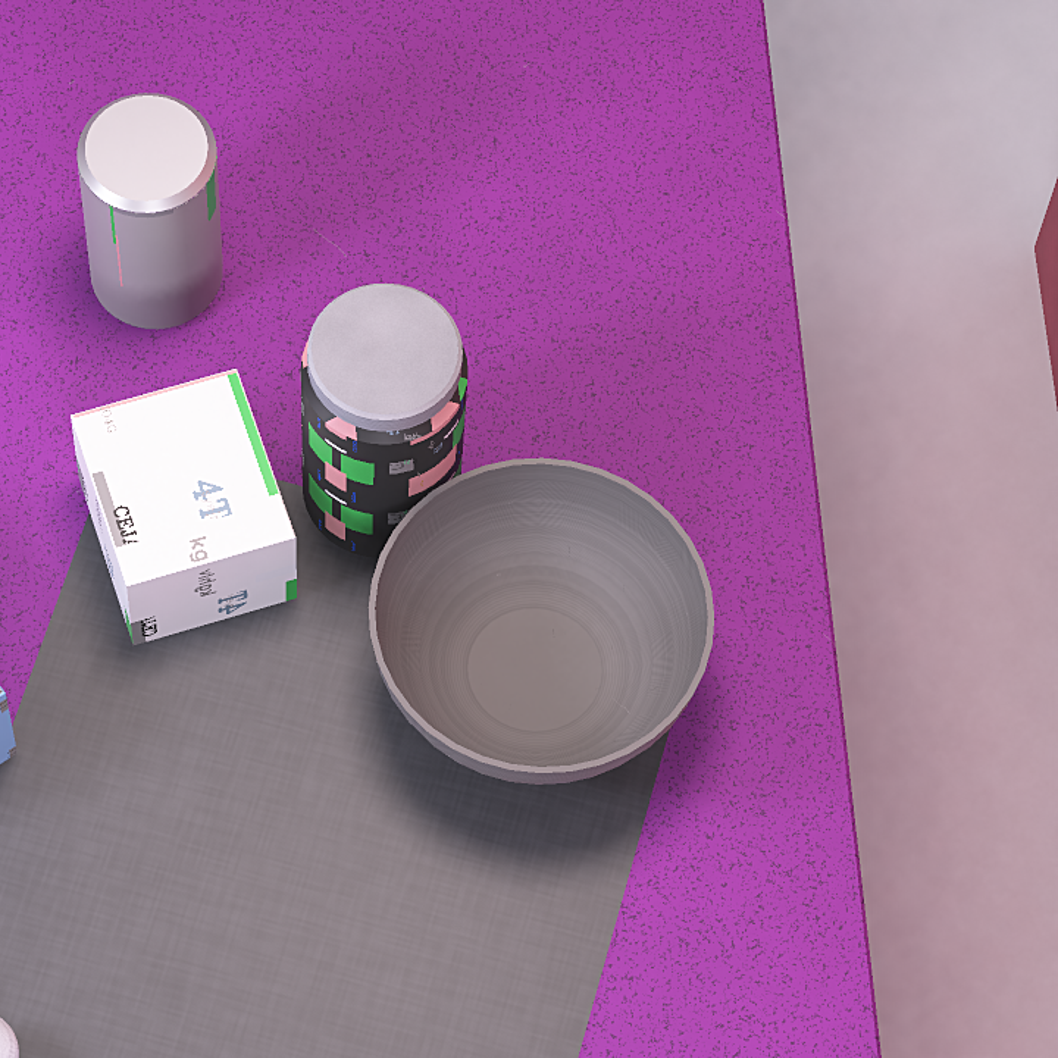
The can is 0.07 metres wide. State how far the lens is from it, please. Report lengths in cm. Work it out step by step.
Physical size ~ 7.0 cm (from the question)
Edges: (83, 218), (218, 203)
Size in pixels = sqrt((218 - 83)**2 + (218 - 203)**2) = 136 px
Focal length ~ 3810 px
Depth = focal length * physical size / size in pixels = 3810 * 7.0 / 136 = 196.1 cm
